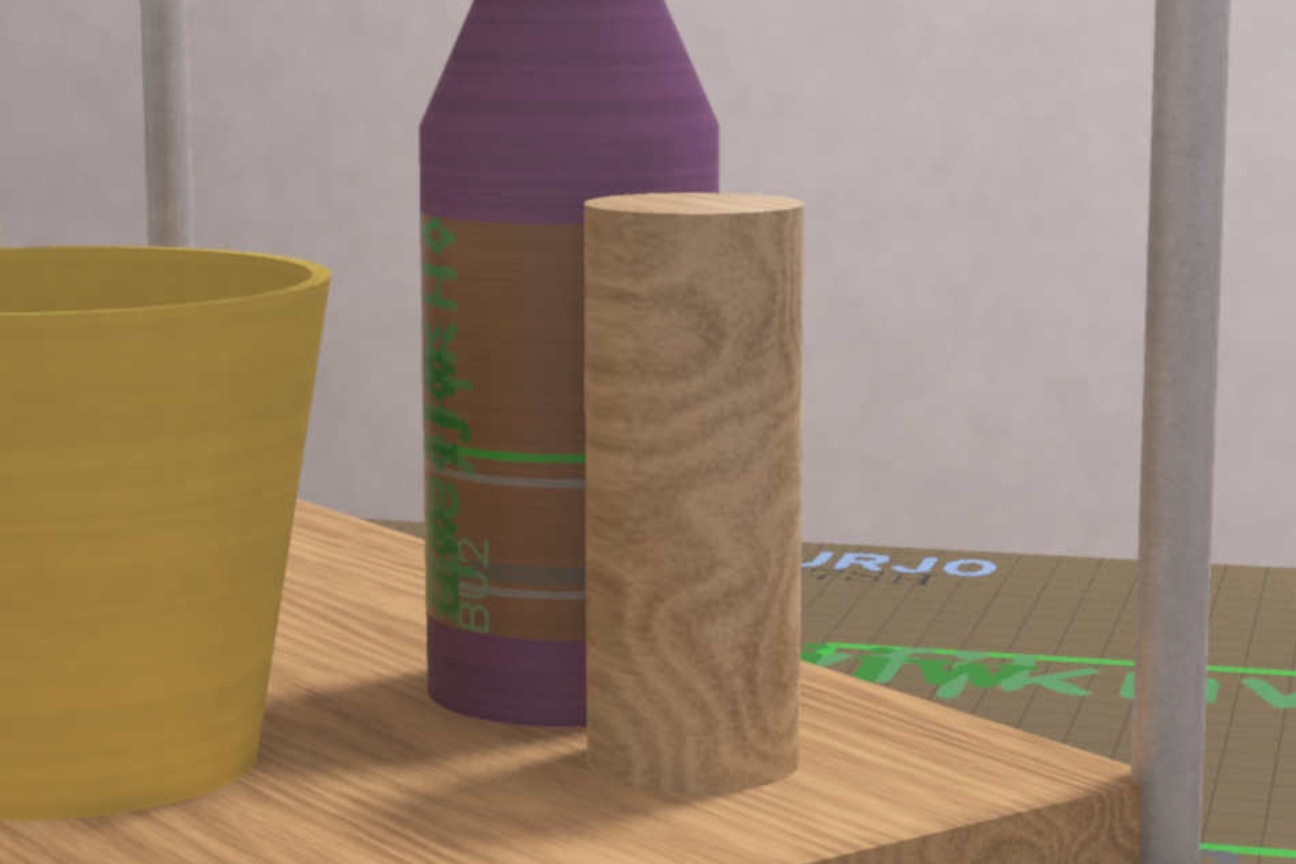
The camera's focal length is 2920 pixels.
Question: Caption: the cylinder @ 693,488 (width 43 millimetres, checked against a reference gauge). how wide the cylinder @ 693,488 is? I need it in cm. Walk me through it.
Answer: Physical size: about 4.3 cm (from the question)
No estimate is needed, so the answer is 4.3 cm.
